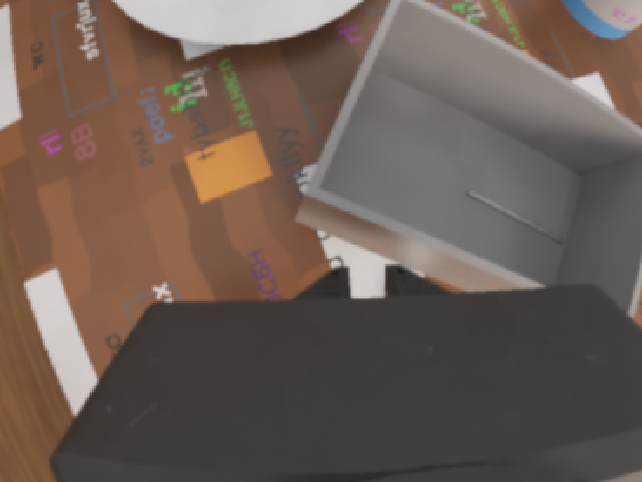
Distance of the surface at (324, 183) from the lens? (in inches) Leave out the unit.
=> 8.1
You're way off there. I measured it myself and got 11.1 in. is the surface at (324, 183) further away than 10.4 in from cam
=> yep
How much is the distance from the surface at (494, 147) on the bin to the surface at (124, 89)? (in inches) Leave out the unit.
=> 10.3
